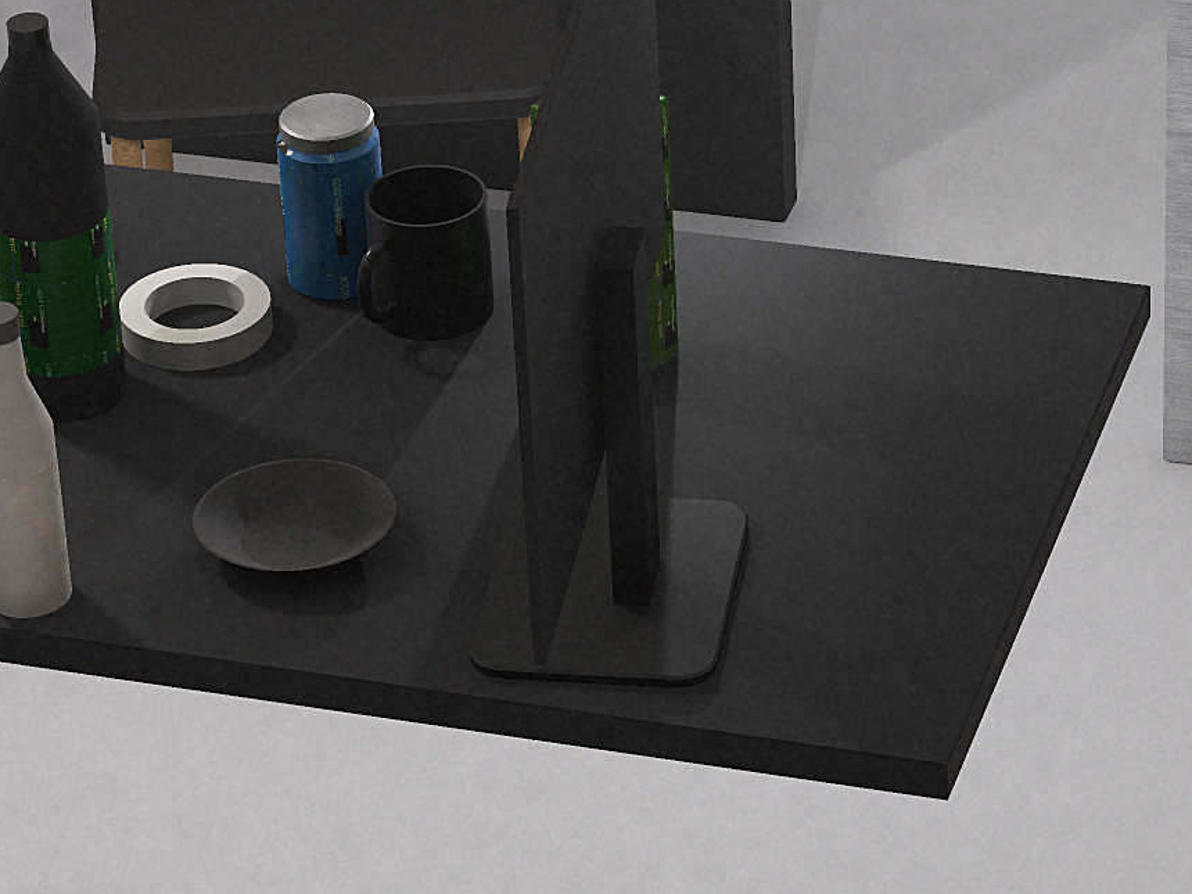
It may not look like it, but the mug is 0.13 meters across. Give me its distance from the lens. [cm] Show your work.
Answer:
Real size ≈ 13.0 cm, as given
Opposite edges: (366, 252), (489, 252)
Apparent size = 489 - 366 = 123 px
Focal length ≈ 5550 px
Depth = focal length · real size / apparent size = 5550 · 13.0 / 123 = 586.6 cm
